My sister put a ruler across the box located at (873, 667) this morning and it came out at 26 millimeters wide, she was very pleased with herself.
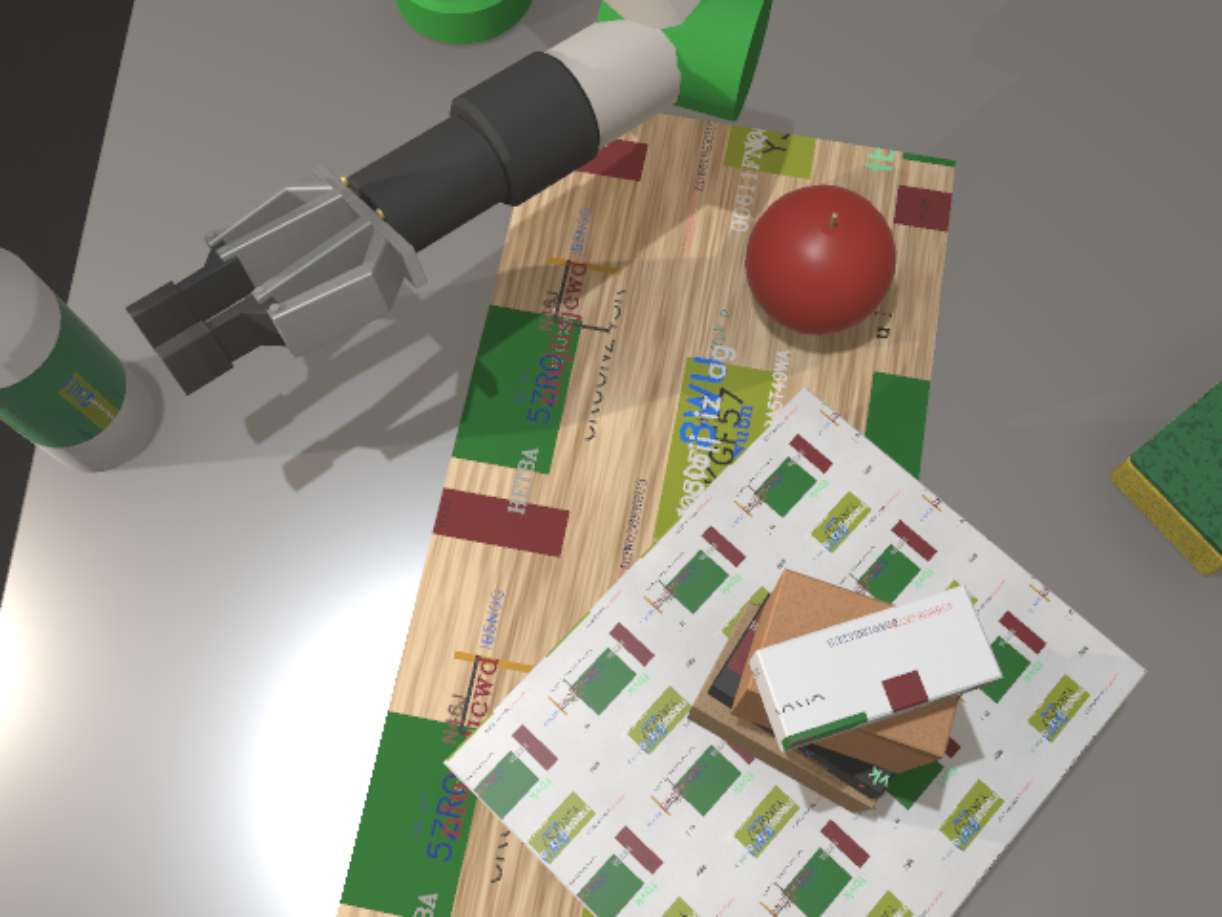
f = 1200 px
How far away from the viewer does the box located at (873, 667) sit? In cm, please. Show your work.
True span ~ 2.6 cm (given)
Endpoints: (859, 618), (891, 717)
Span in pixels = sqrt((891 - 859)**2 + (717 - 618)**2) = 104 px
Distance from the camera = focal length * true span / span in pixels = 1200 * 2.6 / 104 = 30.0 cm
